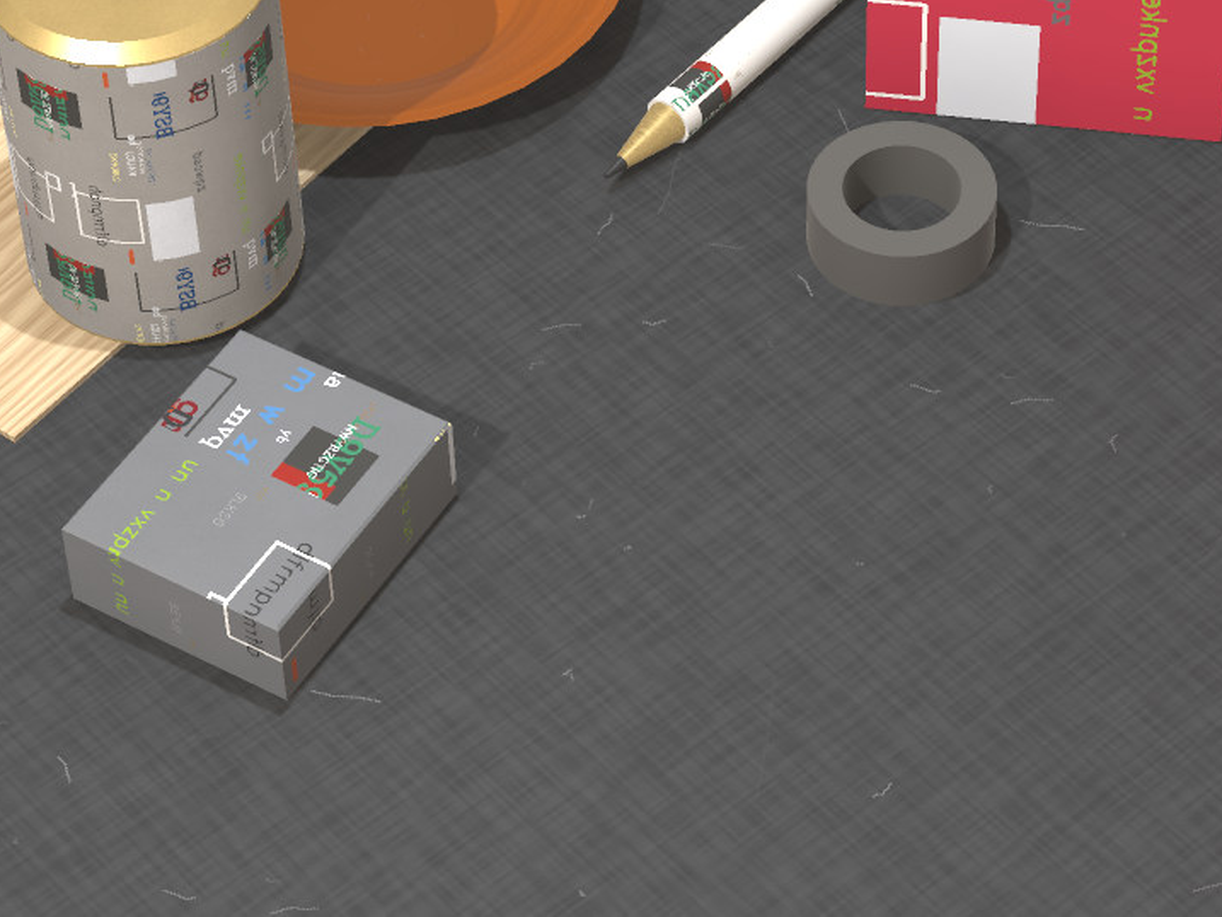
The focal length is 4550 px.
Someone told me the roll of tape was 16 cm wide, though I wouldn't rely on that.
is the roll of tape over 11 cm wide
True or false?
false

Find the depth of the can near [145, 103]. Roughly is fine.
113 cm

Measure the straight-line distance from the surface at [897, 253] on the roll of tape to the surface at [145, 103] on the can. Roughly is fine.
20 cm

